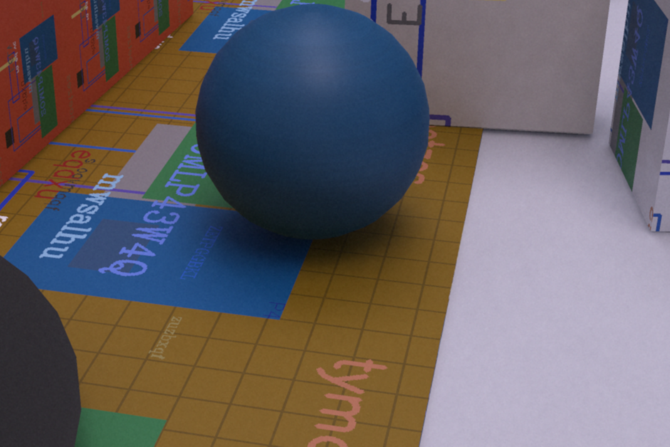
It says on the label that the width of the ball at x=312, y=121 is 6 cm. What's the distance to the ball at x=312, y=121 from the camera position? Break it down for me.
True size = 6.0 cm (your figure)
Edge pixels: (195, 121), (429, 121)
Apparent size = 429 - 195 = 234 px
Focal length ~ 1210 px
Depth = focal length * true size / apparent size = 1210 * 6.0 / 234 = 31.0 cm
